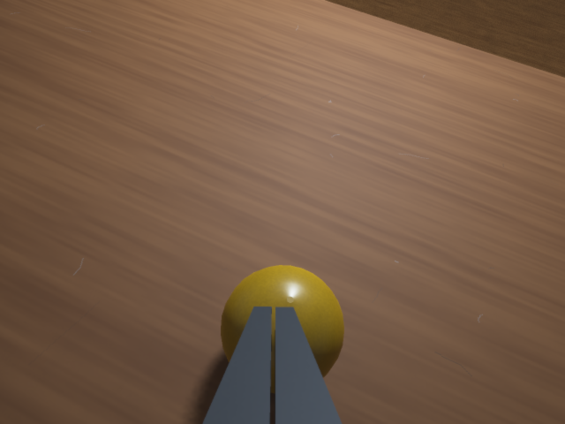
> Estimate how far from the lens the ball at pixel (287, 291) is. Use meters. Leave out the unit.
0.129
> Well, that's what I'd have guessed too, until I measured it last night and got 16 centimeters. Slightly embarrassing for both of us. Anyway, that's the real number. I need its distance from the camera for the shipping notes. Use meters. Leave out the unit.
0.16
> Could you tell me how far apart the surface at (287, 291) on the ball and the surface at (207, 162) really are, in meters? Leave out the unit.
0.137
